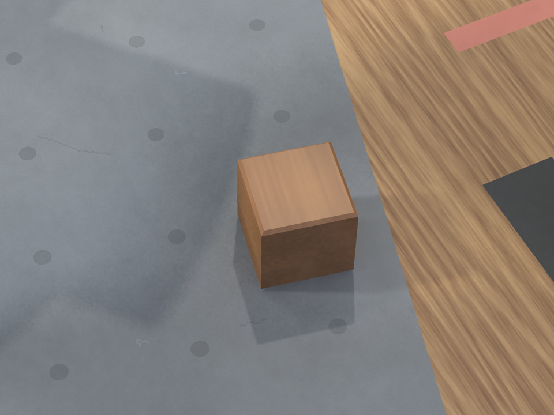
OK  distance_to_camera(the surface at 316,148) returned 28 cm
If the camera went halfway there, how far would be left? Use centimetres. That comes to 14 cm.
